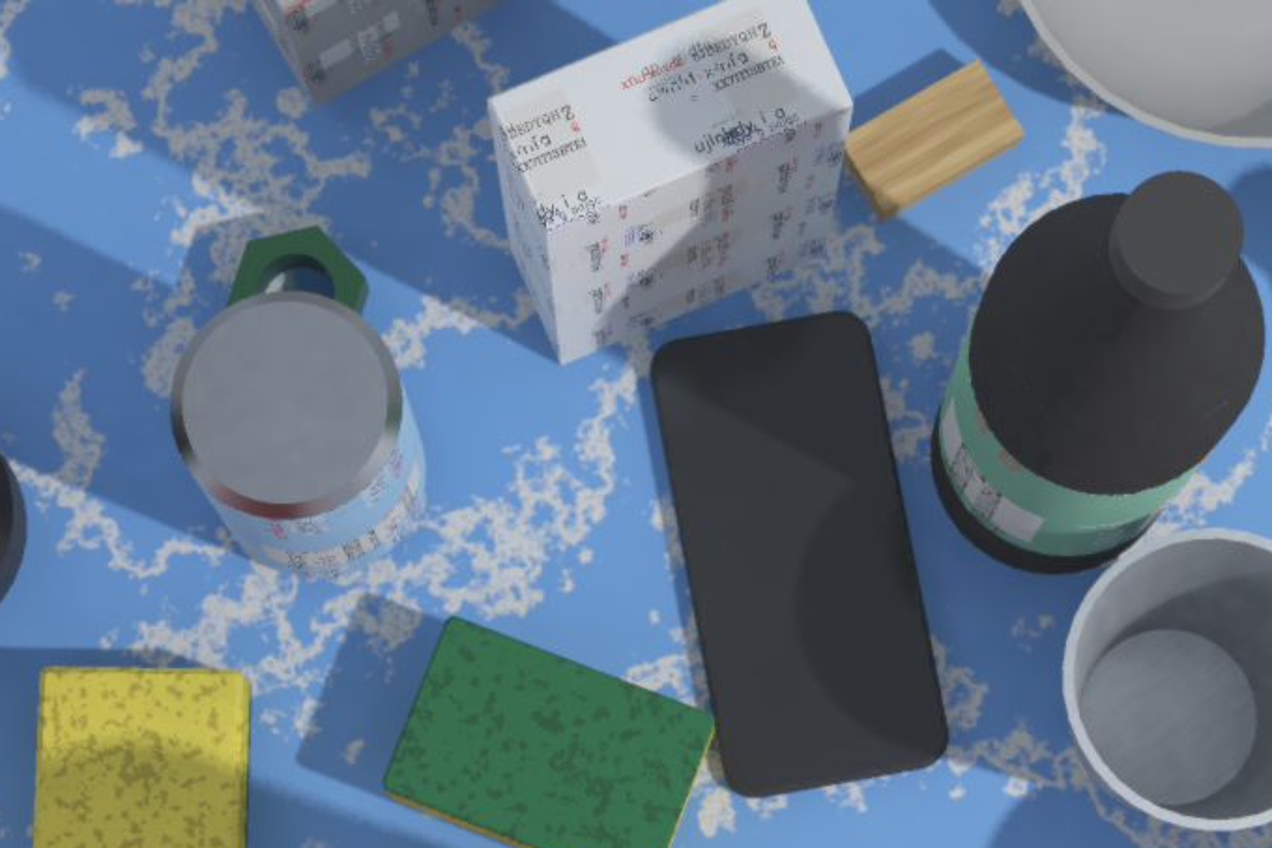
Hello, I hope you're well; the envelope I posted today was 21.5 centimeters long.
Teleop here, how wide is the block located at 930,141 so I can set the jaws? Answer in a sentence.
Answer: Edge to edge, the block located at 930,141 spans 3 centimeters.
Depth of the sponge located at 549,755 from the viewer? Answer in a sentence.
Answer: Relative to the camera, the sponge located at 549,755 sits at a depth of 117 centimeters.
